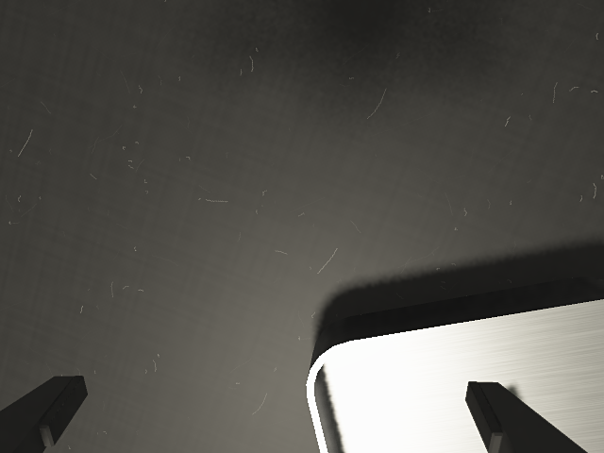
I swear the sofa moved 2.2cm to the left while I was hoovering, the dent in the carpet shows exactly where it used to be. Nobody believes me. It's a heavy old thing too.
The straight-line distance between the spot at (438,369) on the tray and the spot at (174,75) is 23.5cm.
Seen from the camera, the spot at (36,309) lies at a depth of 29cm.
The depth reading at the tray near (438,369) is 26.1cm.
